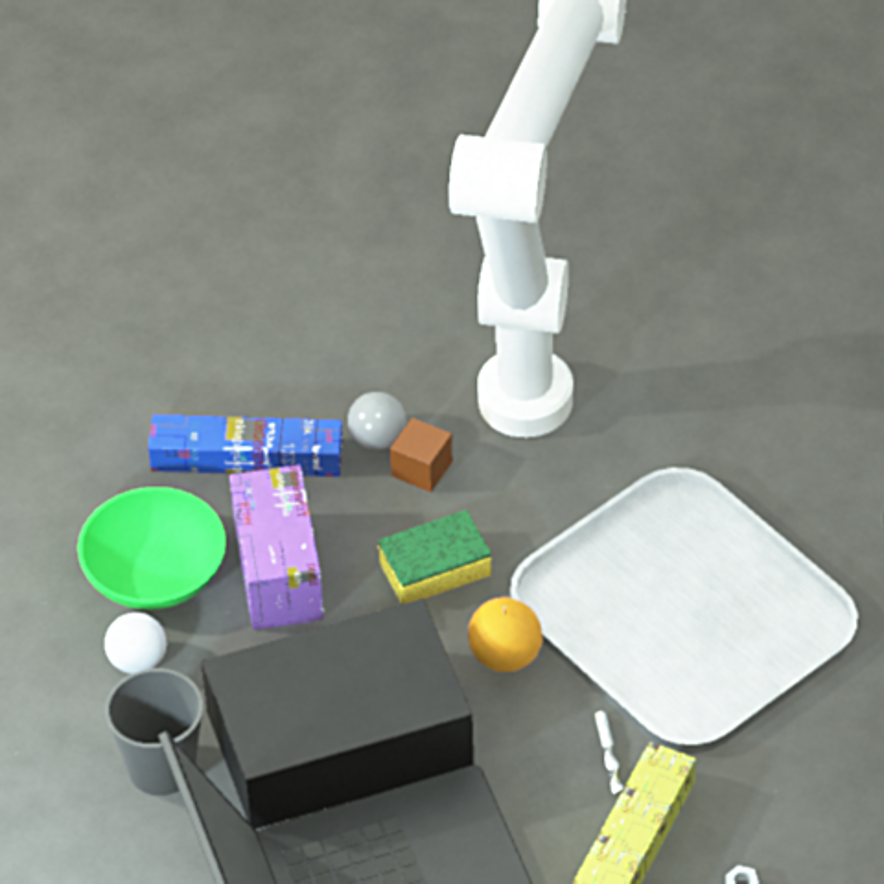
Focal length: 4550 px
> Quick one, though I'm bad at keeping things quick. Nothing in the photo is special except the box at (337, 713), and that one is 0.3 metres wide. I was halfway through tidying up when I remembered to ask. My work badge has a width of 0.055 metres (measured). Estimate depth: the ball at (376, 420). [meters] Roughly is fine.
Approximately 5.9 metres
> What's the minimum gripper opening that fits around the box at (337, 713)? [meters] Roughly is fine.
0.3 metres
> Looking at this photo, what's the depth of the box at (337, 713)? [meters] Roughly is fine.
Approximately 5.6 metres
